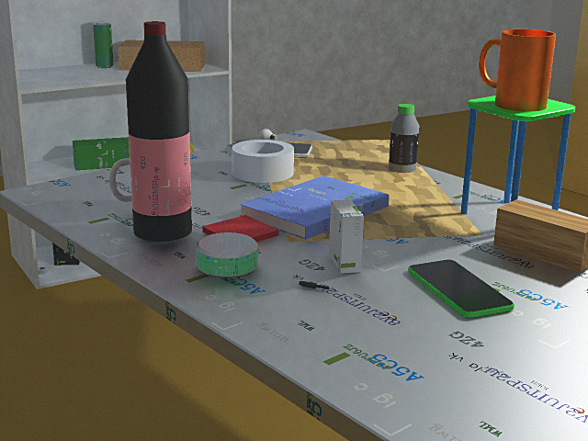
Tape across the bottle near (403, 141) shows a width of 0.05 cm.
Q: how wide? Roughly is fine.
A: Roughly 0.05 m. The 0.05 cm figure must have the wrong number or unit.
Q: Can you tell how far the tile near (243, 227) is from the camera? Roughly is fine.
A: around 1.3 m
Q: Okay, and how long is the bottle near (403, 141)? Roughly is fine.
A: around 0.13 m
